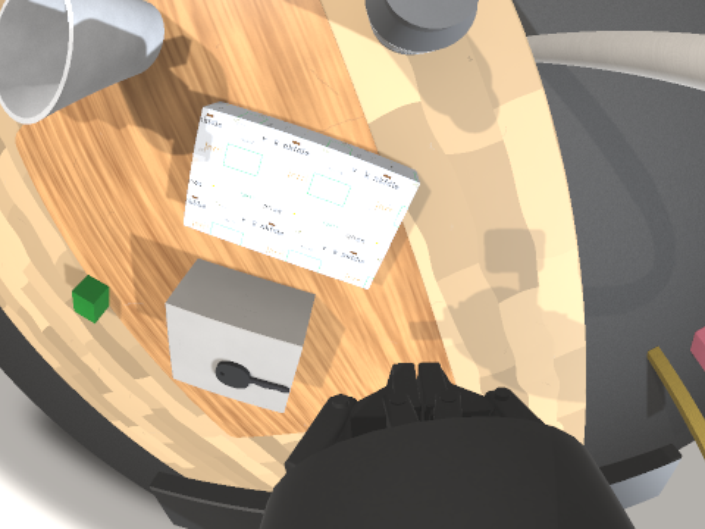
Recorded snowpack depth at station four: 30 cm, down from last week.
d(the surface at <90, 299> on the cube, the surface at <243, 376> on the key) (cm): 16.7
